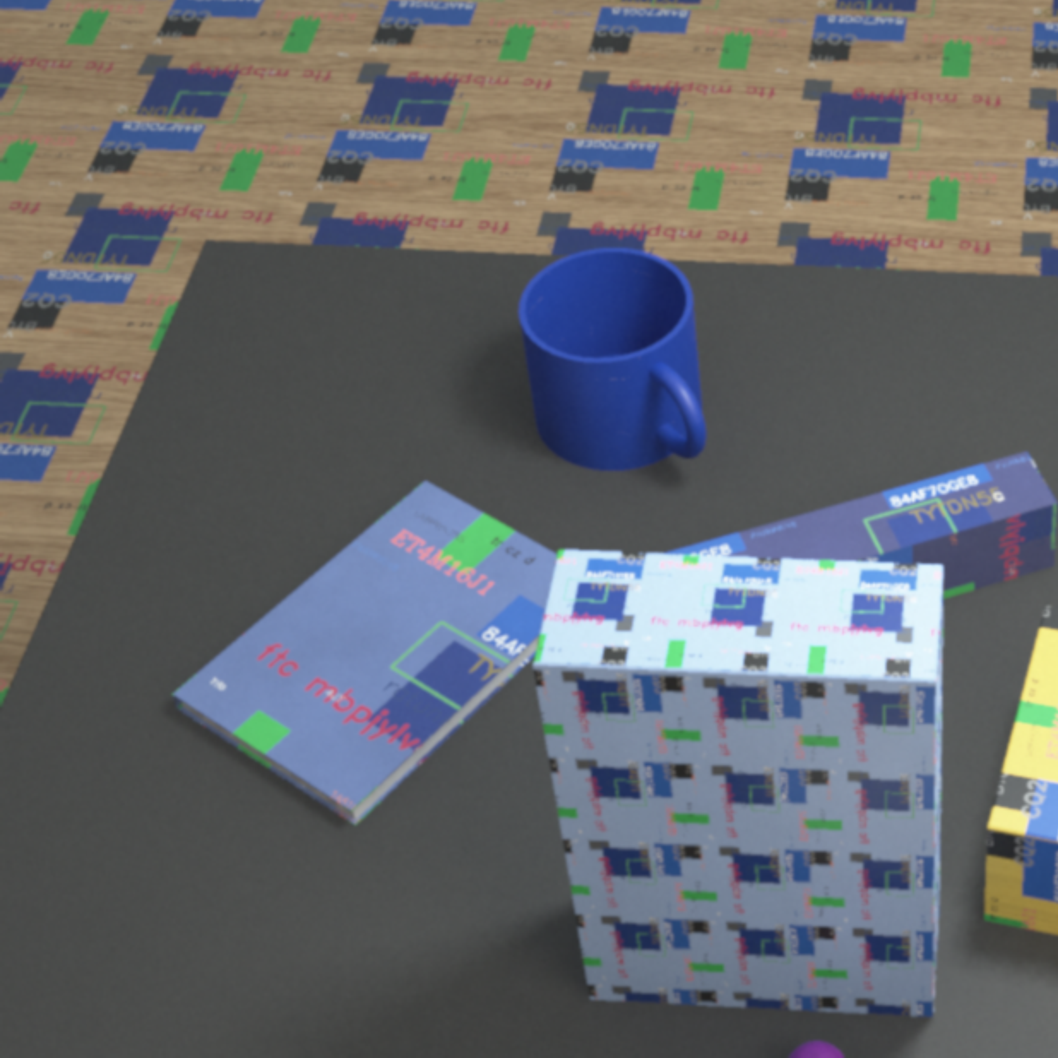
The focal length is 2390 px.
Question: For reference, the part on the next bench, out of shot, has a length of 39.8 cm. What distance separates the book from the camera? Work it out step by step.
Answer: Actual span ≈ 17.3 cm
Endpoints: (261, 762), (509, 529)
Apparent span = sqrt((509 - 261)^2 + (762 - 529)^2) = 340 px
Distance = focal length * actual span / apparent span = 2390 * 17.3 / 340 = 121.6 cm
